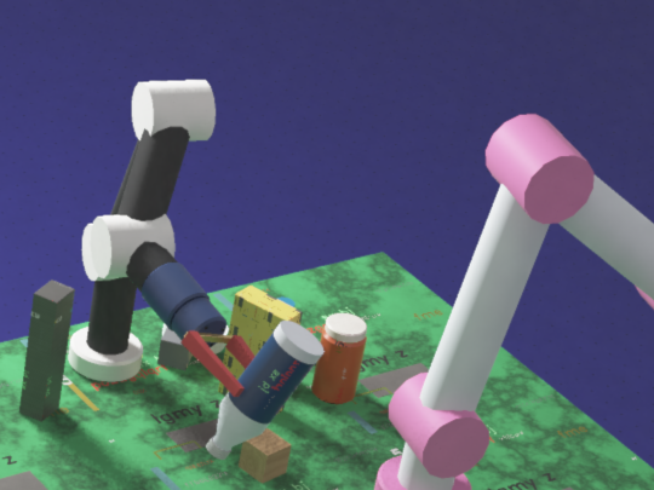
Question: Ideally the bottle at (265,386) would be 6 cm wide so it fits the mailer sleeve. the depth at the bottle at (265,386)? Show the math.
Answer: Physical span ≈ 6.3 cm
Edge pixels: (239, 377), (280, 407)
Apparent span = √((280 - 239)² + (407 - 377)²) = 51 px
Focal length ≈ 2450 px
Depth = focal length · physical span / apparent span = 2450 · 6.3 / 51 = 302.6 cm
